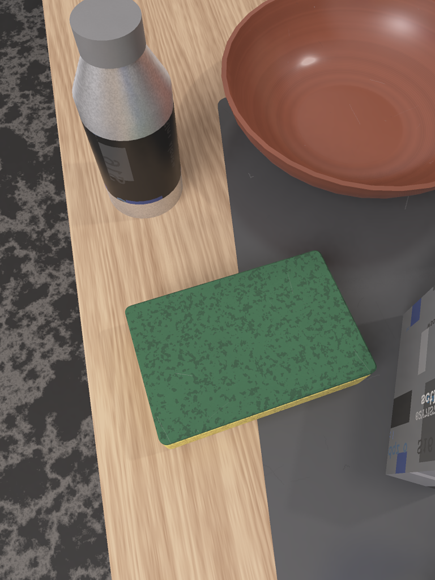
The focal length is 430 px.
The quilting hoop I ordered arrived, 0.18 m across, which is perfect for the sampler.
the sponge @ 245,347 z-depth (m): 0.211
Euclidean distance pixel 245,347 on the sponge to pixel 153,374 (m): 0.046
